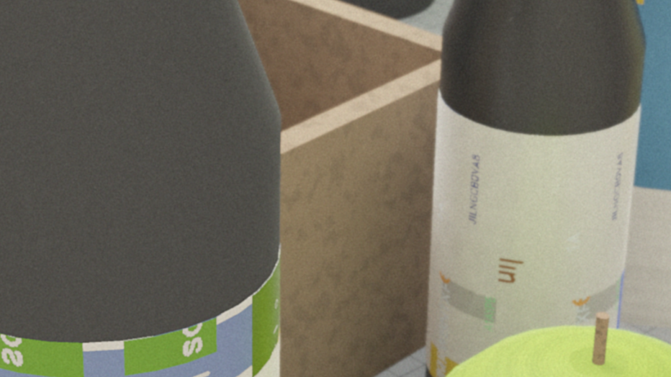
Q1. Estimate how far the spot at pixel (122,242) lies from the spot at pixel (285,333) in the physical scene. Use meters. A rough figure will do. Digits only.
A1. 0.18

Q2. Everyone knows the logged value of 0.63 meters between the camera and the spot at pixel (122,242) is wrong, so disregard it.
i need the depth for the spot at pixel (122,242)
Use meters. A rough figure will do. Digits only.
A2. 0.29

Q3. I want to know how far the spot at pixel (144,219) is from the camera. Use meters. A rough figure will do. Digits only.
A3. 0.29

